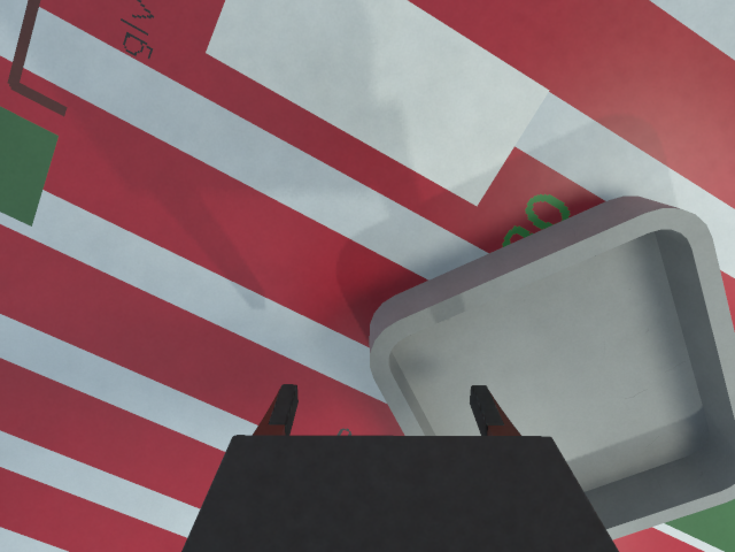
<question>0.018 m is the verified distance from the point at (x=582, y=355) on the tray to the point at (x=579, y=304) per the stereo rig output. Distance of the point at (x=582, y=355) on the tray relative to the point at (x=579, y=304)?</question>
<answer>0.018 m</answer>
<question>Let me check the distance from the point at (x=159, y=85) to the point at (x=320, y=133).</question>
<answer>0.043 m</answer>
